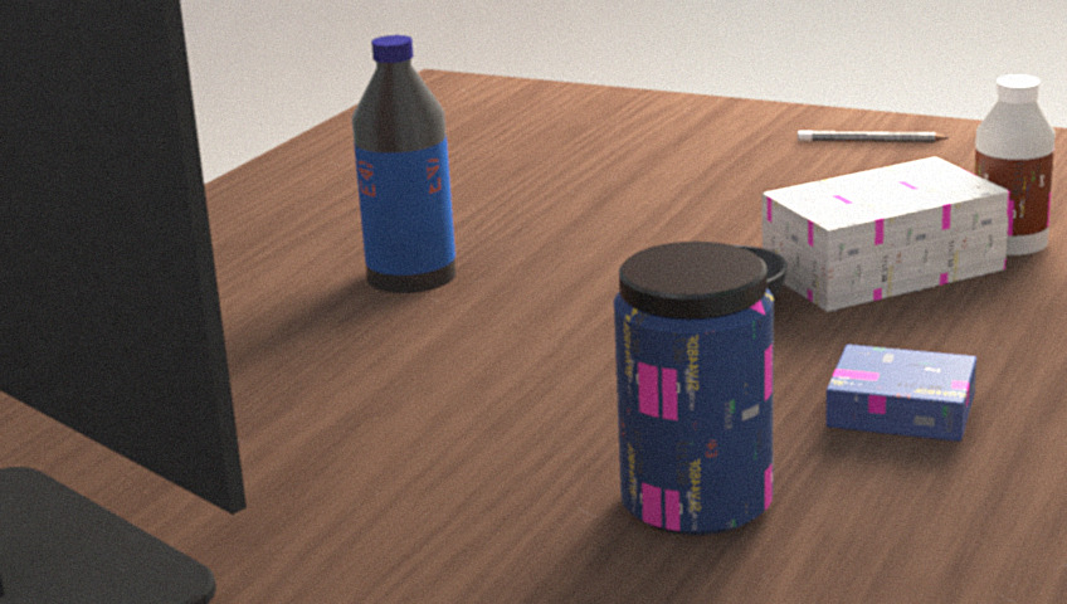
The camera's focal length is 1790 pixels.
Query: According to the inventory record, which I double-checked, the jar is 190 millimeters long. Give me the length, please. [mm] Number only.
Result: 190
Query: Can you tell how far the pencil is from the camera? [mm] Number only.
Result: 1886
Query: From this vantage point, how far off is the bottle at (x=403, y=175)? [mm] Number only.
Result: 1531
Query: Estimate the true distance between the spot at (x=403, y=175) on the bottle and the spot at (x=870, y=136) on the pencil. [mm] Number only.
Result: 590
